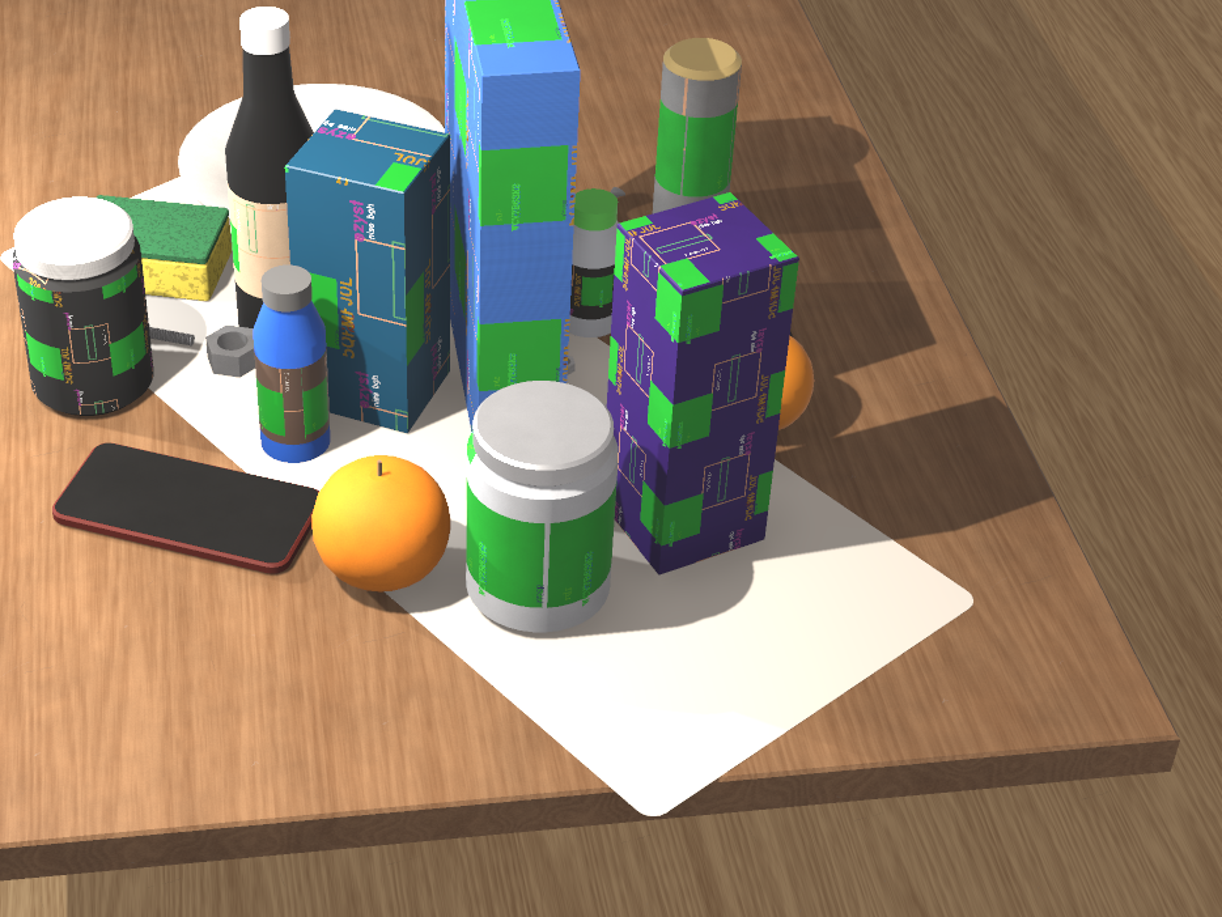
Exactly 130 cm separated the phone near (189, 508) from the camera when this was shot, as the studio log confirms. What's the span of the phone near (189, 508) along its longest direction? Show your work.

Depth ~ 130.0 cm, as given
Edges: (70, 480), (306, 534)
Size in pixels = sqrt((306 - 70)**2 + (534 - 480)**2) = 242 px
Focal length ~ 2200 px
Real size = depth * size in pixels / focal length = 130.0 * 242 / 2200 = 14.3 cm
